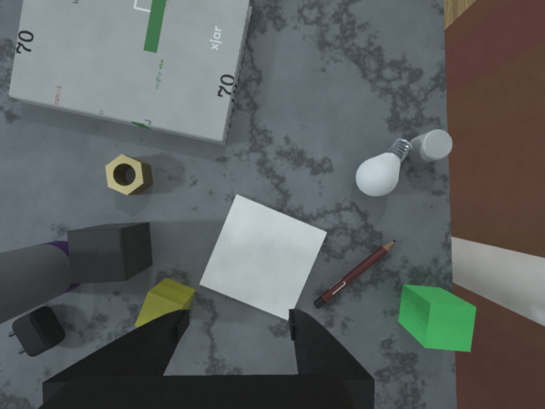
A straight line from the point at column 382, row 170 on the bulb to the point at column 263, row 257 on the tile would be 0.133 meters long.
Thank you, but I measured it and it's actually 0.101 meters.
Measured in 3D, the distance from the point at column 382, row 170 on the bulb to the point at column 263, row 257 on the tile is 0.101 meters.
